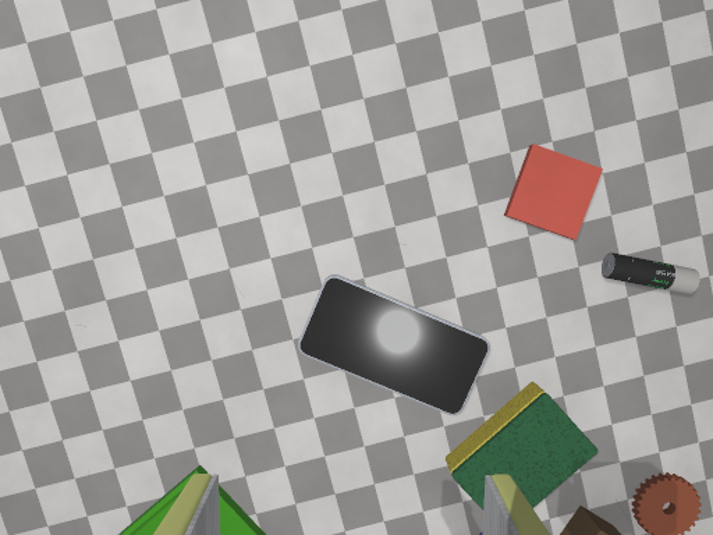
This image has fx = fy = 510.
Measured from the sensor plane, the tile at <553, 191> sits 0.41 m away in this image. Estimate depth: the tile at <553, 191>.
0.41 m

